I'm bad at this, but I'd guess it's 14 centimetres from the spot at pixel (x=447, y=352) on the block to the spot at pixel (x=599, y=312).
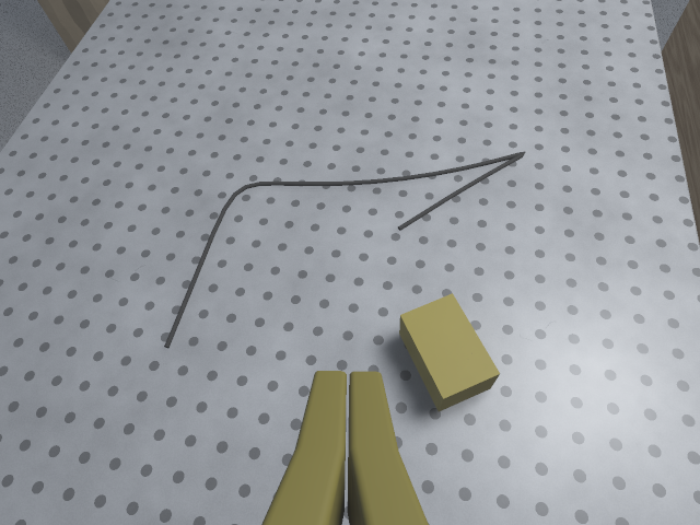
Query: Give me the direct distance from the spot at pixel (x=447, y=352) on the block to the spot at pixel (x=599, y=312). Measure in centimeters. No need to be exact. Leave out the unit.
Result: 12
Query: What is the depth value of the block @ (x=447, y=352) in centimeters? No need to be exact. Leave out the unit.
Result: 28
